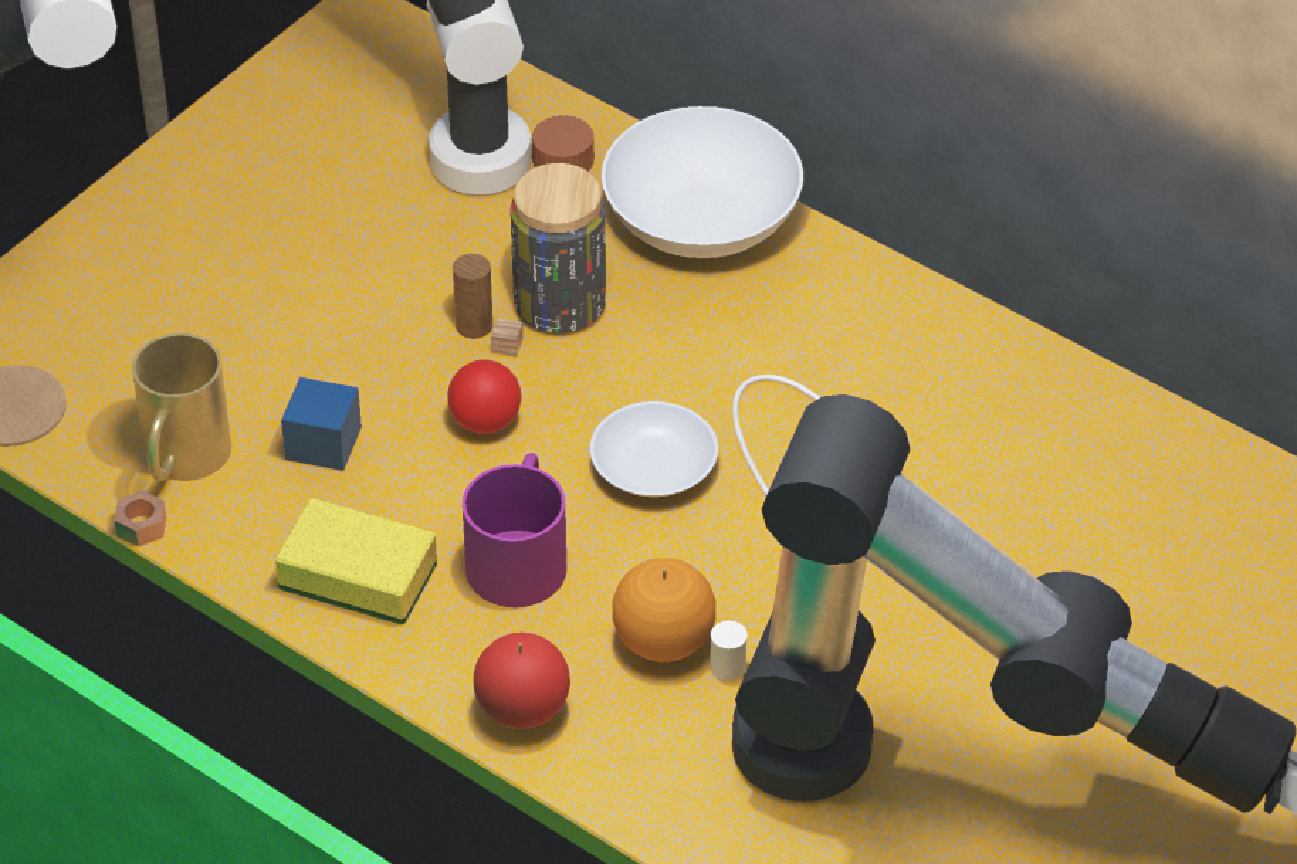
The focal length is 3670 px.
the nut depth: 2.99 m.
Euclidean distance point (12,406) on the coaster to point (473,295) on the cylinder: 0.4 m.
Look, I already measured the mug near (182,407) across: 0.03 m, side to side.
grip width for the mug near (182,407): 0.03 m.
